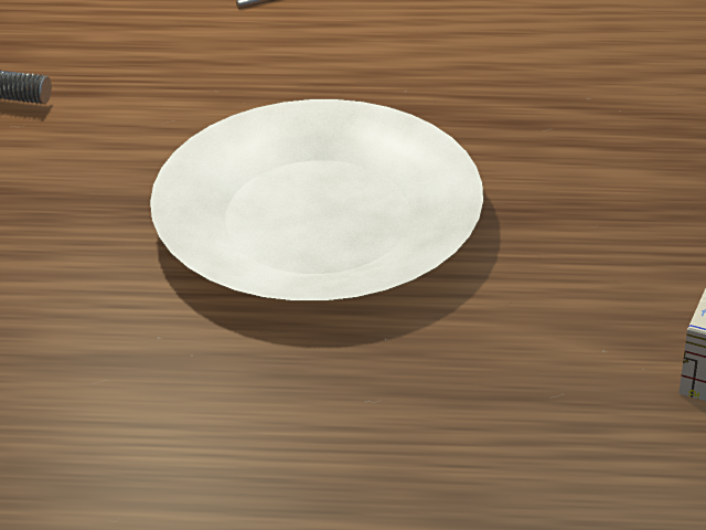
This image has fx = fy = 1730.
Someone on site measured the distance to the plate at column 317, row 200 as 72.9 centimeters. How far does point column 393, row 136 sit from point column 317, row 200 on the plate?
4.8 centimeters
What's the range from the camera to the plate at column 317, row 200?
72.9 centimeters
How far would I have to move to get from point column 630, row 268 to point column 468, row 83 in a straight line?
14.8 centimeters
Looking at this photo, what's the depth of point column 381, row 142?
75 centimeters
